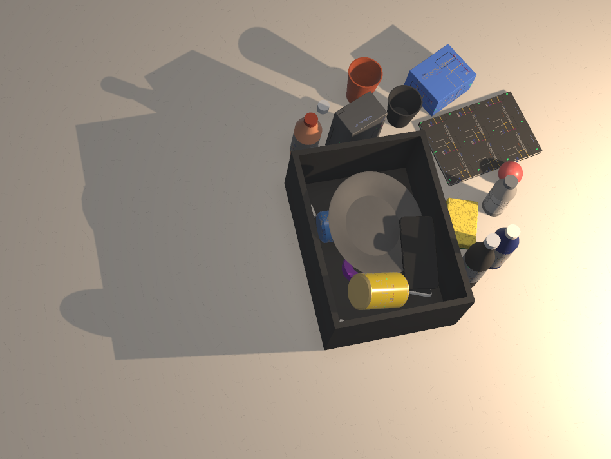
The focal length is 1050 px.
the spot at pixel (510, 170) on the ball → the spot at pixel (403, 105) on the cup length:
30cm
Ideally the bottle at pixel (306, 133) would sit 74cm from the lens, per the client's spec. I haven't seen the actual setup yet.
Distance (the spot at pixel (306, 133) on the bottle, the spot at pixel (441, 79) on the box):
38cm
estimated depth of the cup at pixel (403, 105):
248cm
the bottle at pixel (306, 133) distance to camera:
229cm
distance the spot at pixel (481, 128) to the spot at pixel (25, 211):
107cm
